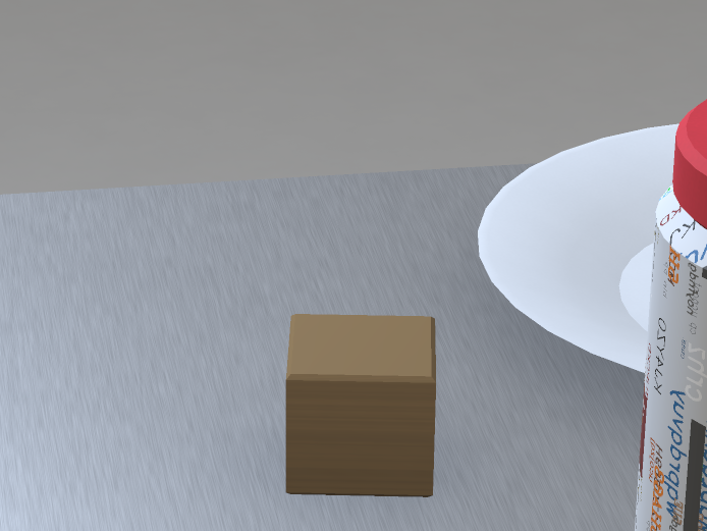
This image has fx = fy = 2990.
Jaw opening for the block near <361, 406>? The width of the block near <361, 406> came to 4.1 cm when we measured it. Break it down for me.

Physical size = 4.1 cm (your figure)
There's nothing to calculate: the width is 4.1 cm.
